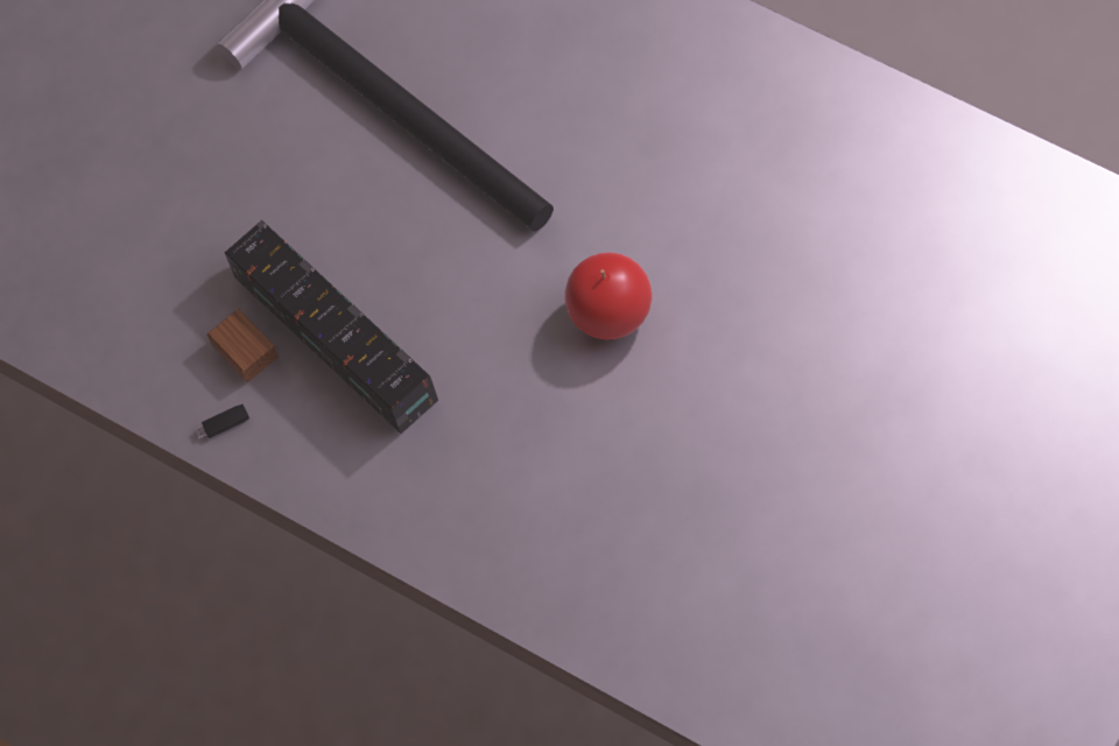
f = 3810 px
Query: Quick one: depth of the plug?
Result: 2.8 meters
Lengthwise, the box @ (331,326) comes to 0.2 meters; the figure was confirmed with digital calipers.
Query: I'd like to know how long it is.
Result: 0.2 meters
